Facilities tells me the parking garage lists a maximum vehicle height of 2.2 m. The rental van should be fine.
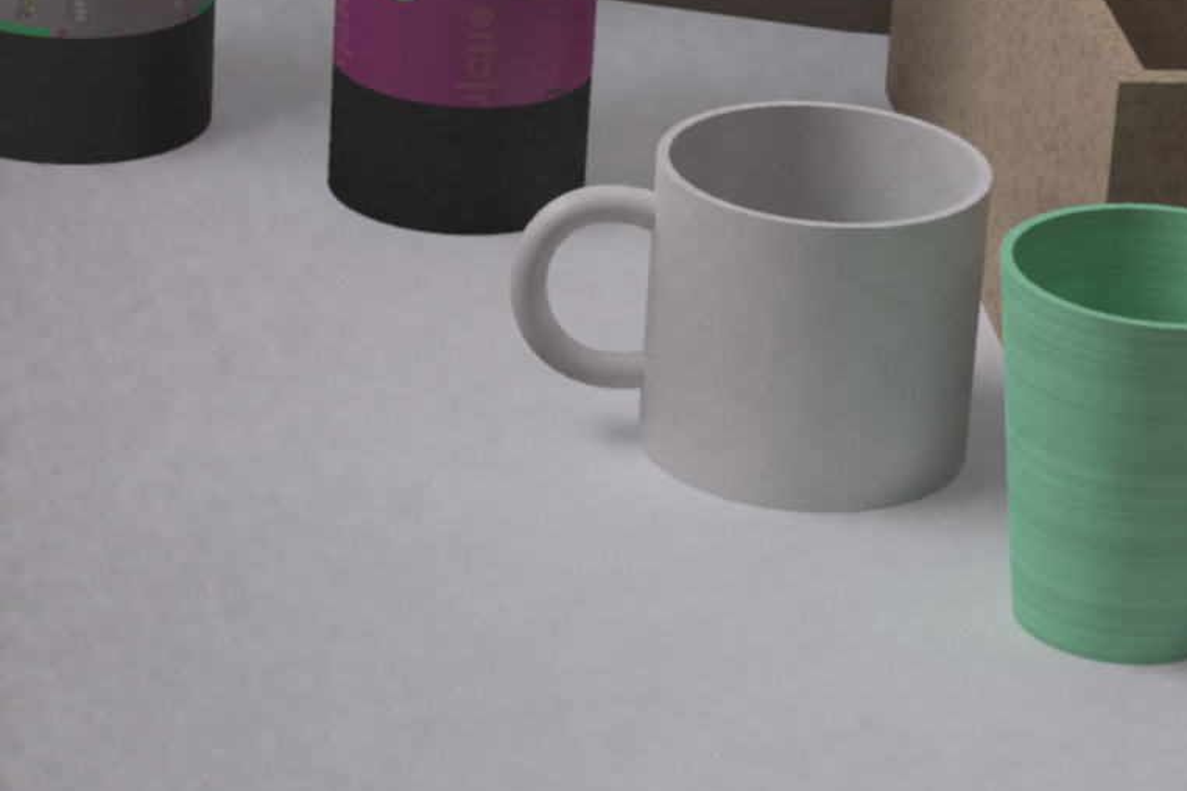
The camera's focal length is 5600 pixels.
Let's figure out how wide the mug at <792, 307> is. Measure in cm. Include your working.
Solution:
Depth ≈ 147.4 cm
Opposite edges: (509, 278), (978, 323)
Size in pixels = √((978 − 509)² + (323 − 278)²) = 471 px
True size = depth × size in pixels ÷ focal length = 147.4 × 471 ÷ 5600 = 12.4 cm
